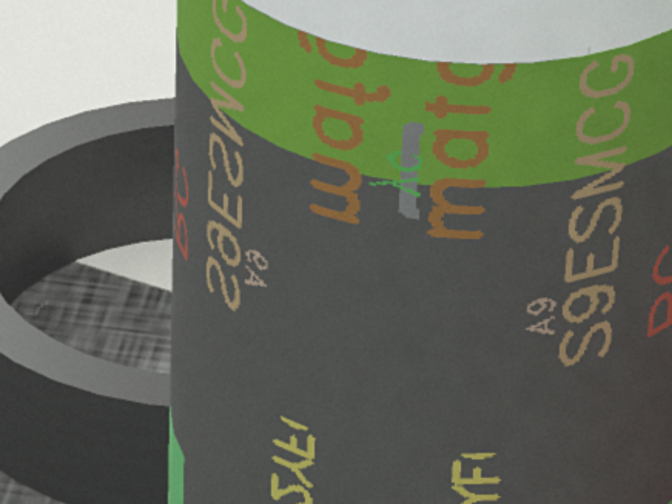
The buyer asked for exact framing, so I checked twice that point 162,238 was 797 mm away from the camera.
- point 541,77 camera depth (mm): 566
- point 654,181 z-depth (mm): 585
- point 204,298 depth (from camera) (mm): 608
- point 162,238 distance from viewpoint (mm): 797
